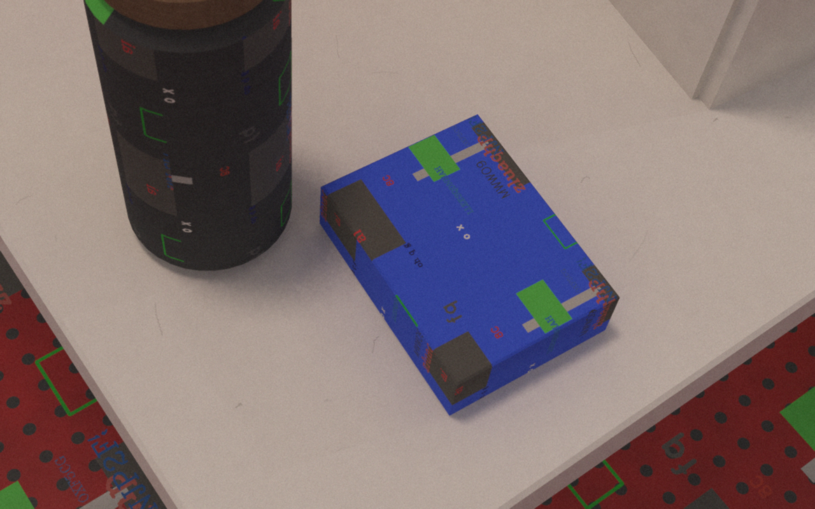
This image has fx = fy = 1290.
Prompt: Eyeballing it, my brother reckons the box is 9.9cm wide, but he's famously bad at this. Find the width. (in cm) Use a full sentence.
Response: The span of the box from edge to edge is 7.3 centimeters.

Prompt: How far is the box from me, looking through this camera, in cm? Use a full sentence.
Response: The distance between the lens and the box is 45.6 centimeters.

